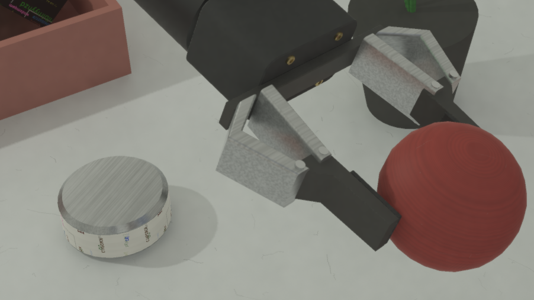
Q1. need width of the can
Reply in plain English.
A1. 83 millimeters

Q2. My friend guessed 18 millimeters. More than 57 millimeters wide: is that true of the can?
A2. Yes.

